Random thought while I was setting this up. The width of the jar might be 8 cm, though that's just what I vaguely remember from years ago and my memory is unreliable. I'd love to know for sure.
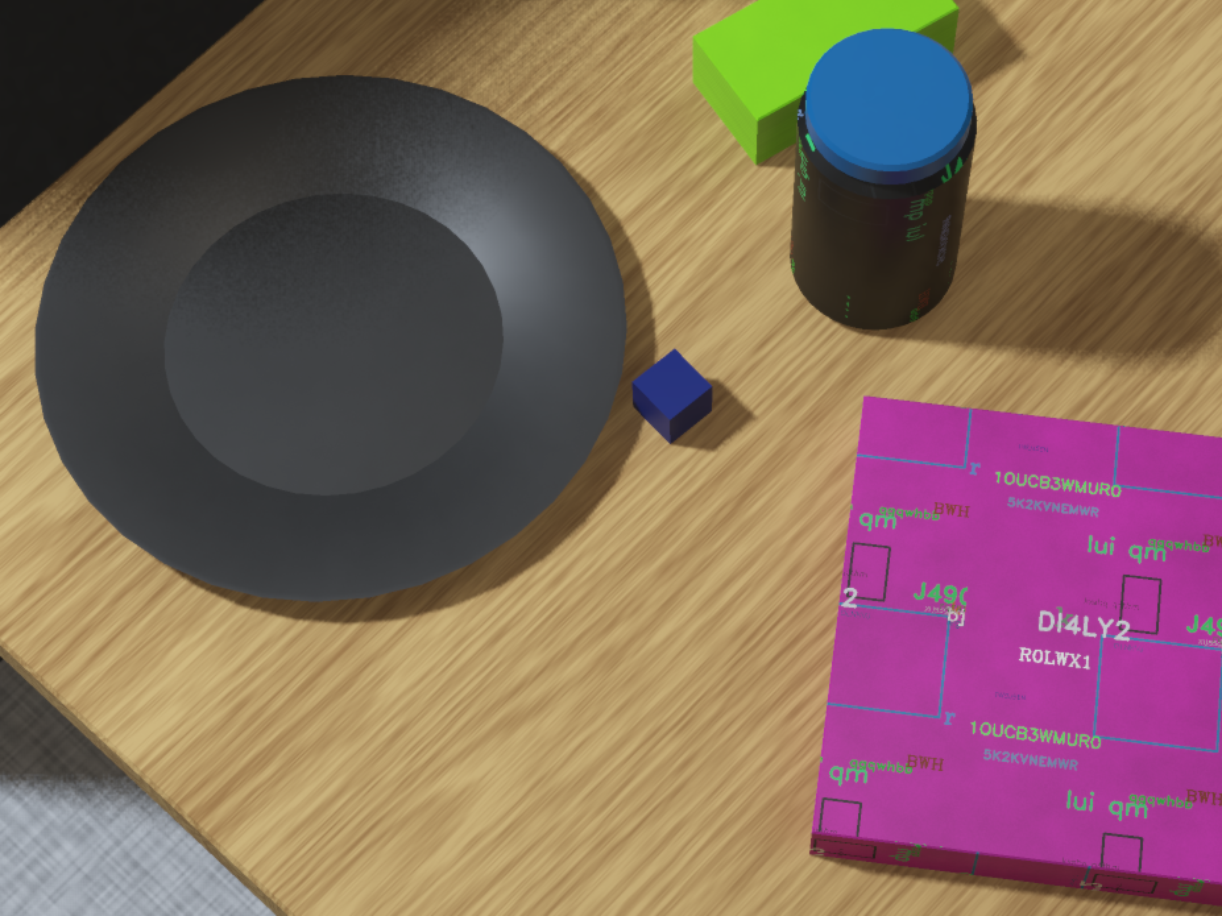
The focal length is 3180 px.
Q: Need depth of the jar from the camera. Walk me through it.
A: True size ≈ 7.4 cm
Edges: (795, 174), (968, 183)
Size in the image = √((968 - 795)² + (183 - 174)²) = 173 px
Depth = focal length · true size / size in the image = 3180 · 7.4 / 173 = 136.0 cm
